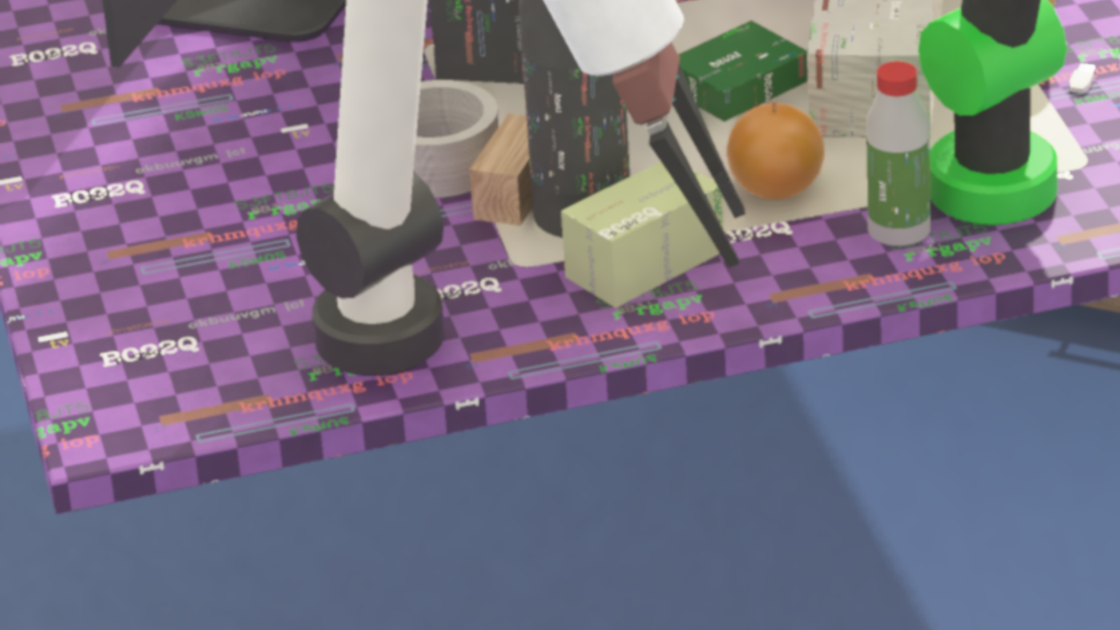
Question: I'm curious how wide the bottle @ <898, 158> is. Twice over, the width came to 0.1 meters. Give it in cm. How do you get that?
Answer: Physical size = 10.0 cm (your figure)
No estimate is needed, so the answer is 10.0 cm.
